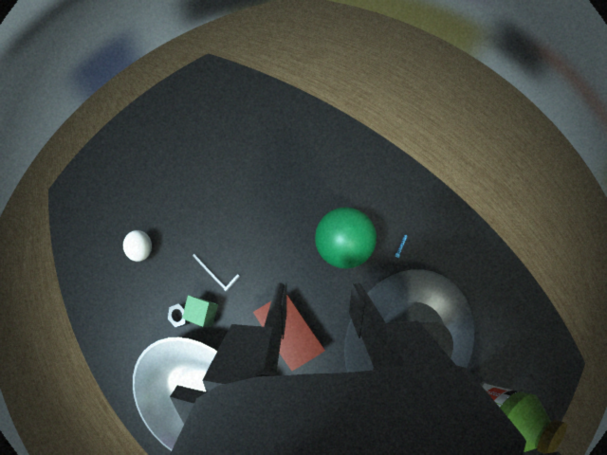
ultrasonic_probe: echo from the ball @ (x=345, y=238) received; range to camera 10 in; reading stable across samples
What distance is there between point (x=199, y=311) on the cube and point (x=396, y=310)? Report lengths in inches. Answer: Roughly 10.7 in.
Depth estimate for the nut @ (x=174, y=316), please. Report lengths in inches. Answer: Roughly 11.3 in.
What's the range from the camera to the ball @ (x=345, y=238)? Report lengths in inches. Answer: 10 in.
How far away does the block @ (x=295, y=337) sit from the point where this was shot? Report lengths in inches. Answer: Roughly 10.2 in.
